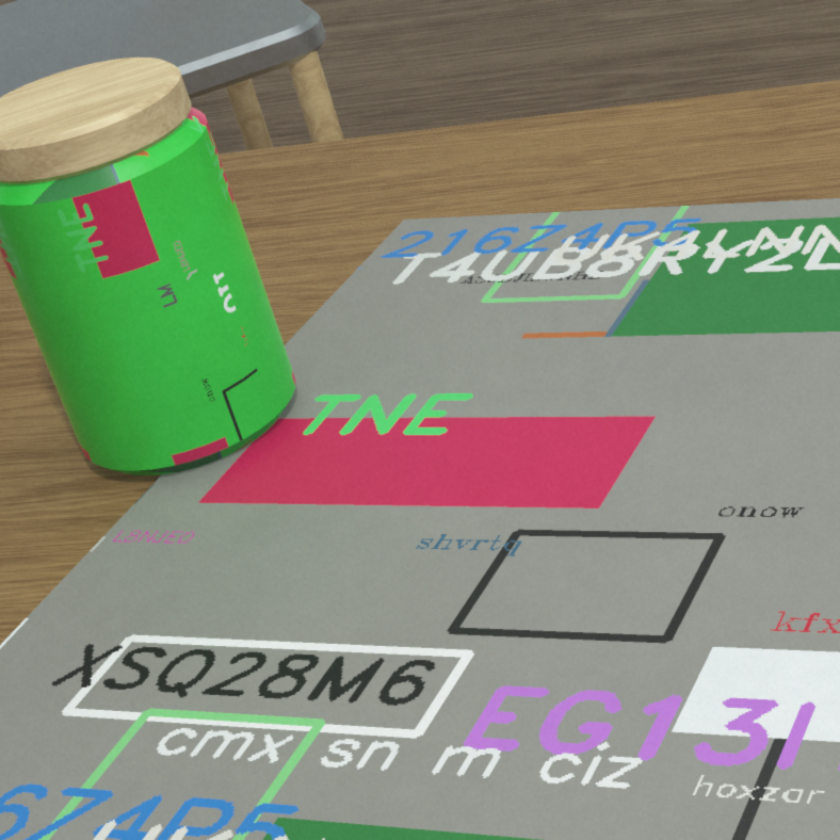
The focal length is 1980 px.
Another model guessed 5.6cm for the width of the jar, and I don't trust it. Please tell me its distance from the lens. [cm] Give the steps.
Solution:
True span ≈ 7.7 cm
Edge pixels: (22, 306), (243, 229)
Apparent span = sqrt((243 - 22)^2 + (306 - 229)^2) = 234 px
Depth = focal length * true span / apparent span = 1980 * 7.7 / 234 = 65.2 cm
